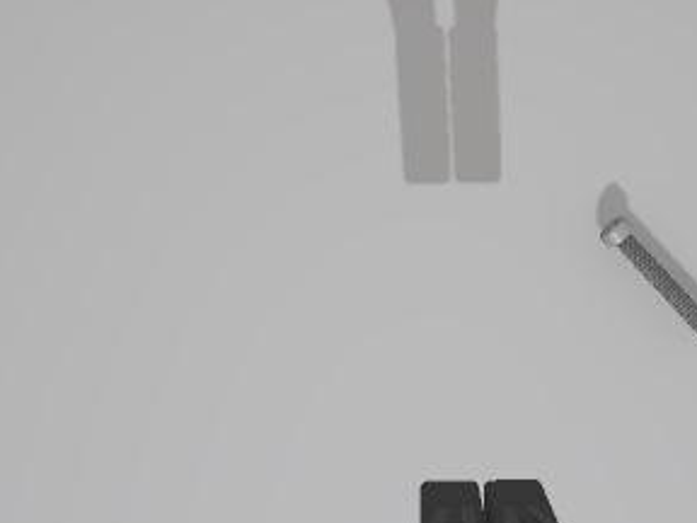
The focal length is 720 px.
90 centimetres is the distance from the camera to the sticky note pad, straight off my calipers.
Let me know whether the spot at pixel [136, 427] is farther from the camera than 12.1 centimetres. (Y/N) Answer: Y
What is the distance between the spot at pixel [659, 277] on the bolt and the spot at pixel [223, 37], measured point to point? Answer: roughly 11.8 centimetres
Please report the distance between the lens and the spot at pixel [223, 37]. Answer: roughly 17.2 centimetres
